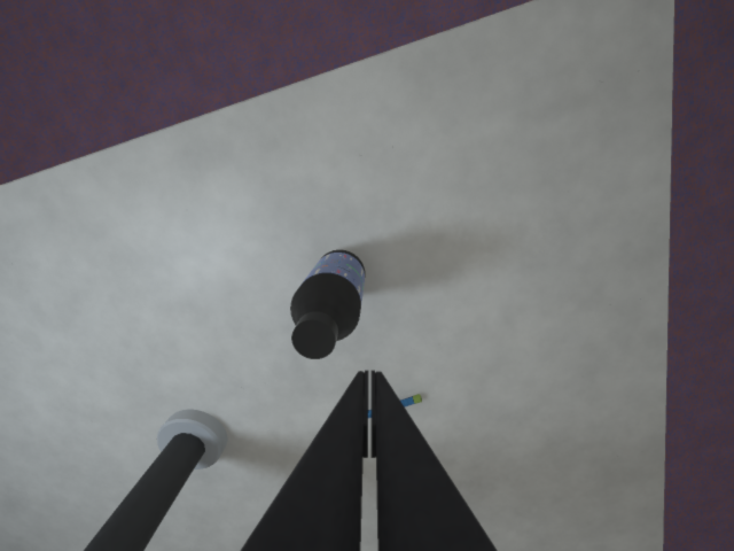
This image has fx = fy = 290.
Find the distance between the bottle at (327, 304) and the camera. 213 millimeters
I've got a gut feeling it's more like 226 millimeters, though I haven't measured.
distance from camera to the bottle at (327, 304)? 213 millimeters
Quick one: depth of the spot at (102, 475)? 451 millimeters
